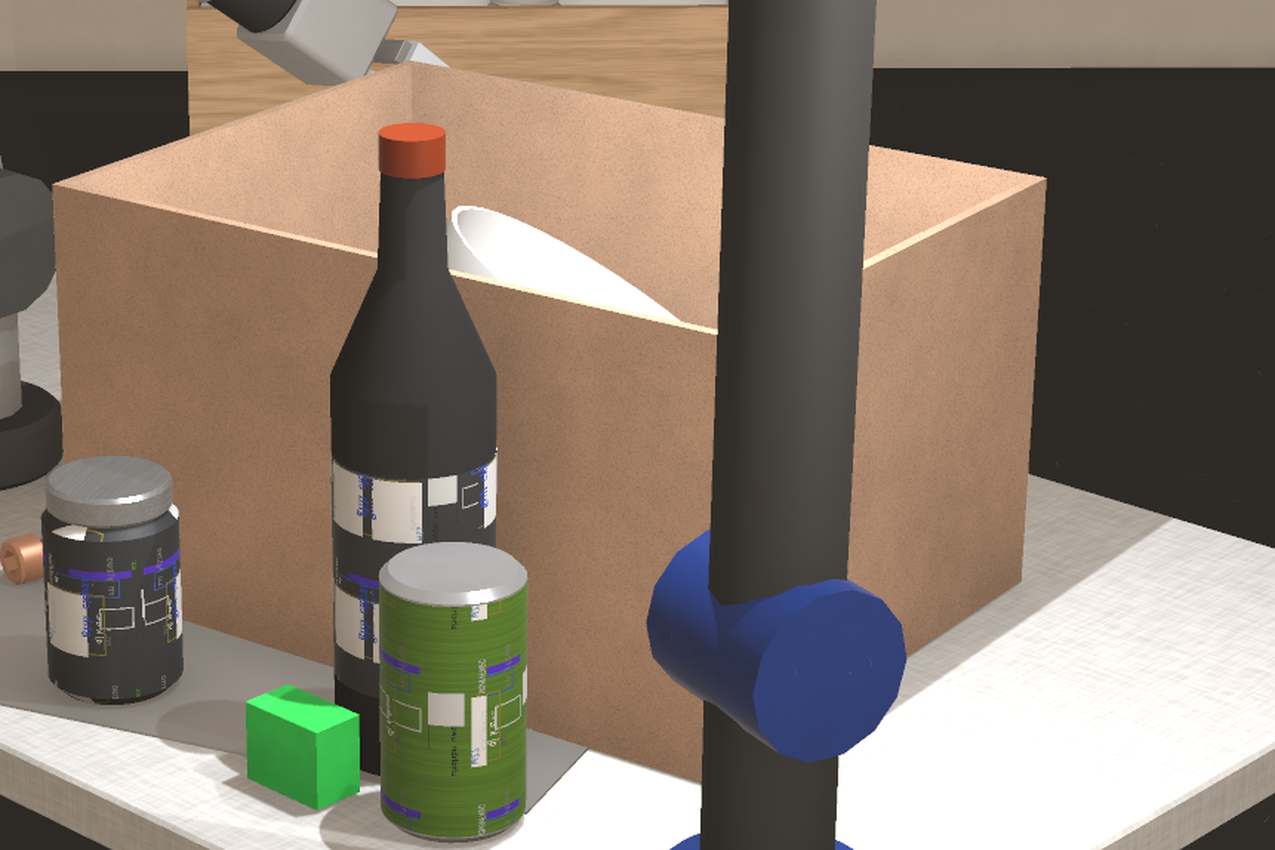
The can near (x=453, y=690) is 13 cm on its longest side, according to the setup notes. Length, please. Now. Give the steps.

True size = 13.0 cm (as stated)
There's nothing to calculate: the length is 13.0 cm.
